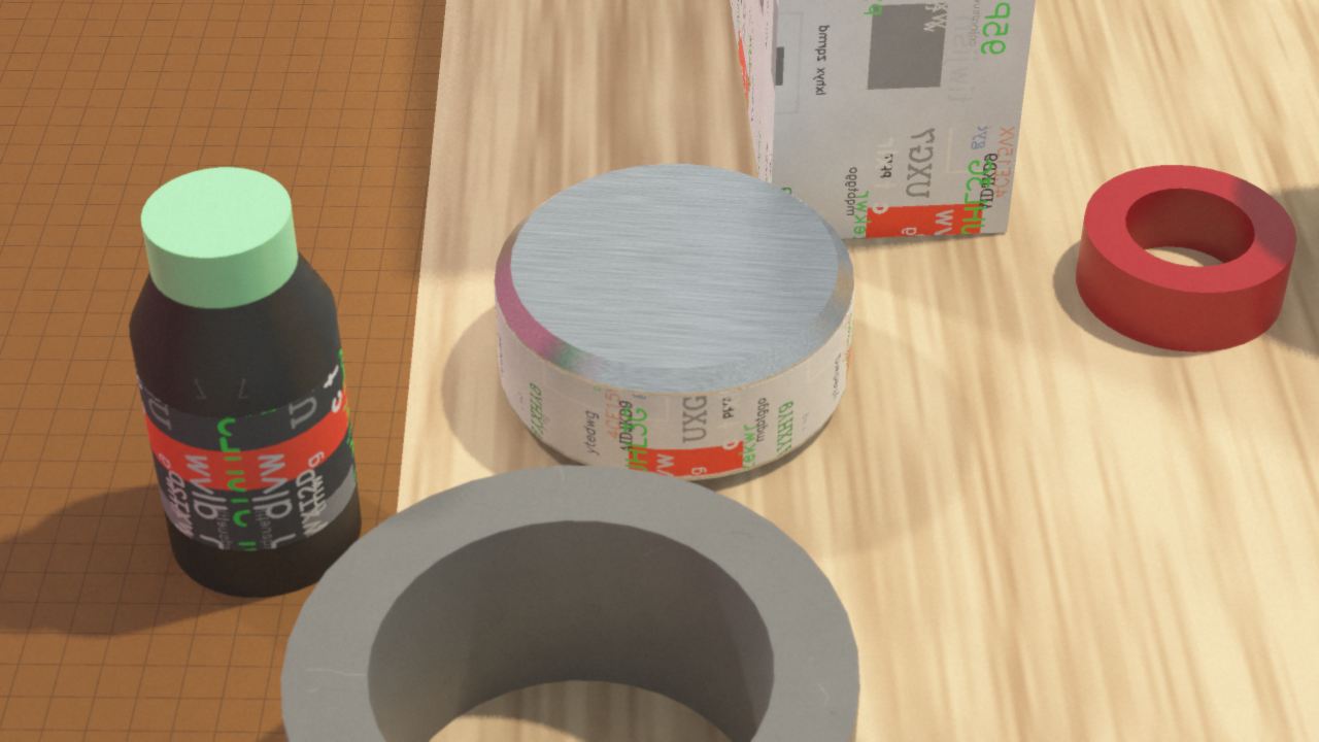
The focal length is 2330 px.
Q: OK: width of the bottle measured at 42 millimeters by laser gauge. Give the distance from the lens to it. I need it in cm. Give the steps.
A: Actual size ≈ 4.2 cm (your figure)
Endpoints: (141, 396), (343, 368)
Size in pixels = √((343 - 141)² + (396 - 368)²) = 204 px
Depth = focal length × actual size / size in pixels = 2330 × 4.2 / 204 = 48.0 cm
